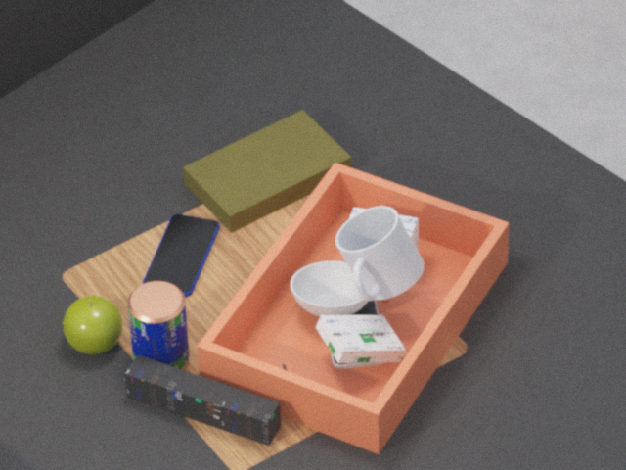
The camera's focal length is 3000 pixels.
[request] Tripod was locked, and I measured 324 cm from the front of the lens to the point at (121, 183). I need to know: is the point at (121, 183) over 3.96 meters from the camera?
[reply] No
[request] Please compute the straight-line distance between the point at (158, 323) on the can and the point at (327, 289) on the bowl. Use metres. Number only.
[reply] 0.21
